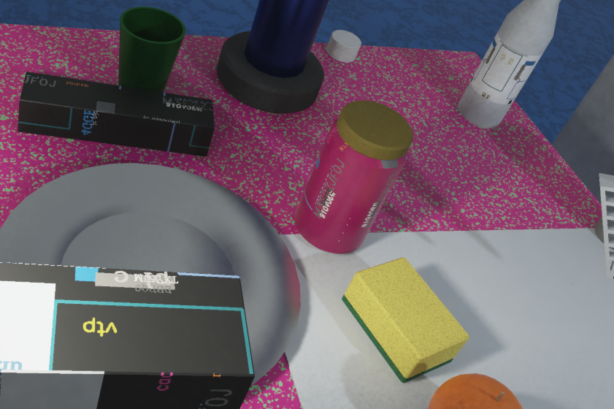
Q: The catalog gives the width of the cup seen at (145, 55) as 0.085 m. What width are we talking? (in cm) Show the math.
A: Actual size ≈ 8.5 cm (your figure)
There's nothing to calculate: the width is 8.5 cm.
